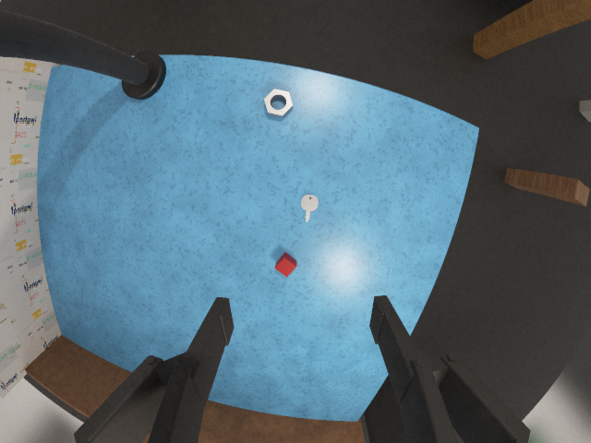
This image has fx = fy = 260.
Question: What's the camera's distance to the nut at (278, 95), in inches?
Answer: 14.1 inches

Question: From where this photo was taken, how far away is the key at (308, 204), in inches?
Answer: 16.2 inches

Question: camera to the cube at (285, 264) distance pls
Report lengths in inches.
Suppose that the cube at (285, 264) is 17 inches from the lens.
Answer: 17 inches

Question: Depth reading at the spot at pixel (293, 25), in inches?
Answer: 46.3 inches

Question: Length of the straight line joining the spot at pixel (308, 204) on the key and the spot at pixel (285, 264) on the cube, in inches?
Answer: 4.3 inches

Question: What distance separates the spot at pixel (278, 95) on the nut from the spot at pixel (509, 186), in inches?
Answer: 71.8 inches

